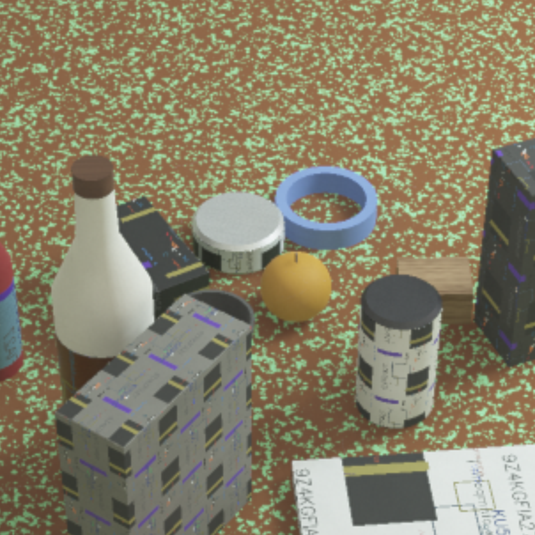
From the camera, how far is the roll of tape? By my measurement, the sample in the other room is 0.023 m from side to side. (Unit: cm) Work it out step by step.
Real size ≈ 9.1 cm
Opposite edges: (279, 208), (376, 208)
Size in the image = 376 - 279 = 97 px
Focal length ≈ 1830 px
Depth = focal length × real size / size in the image = 1830 × 9.1 / 97 = 171.7 cm
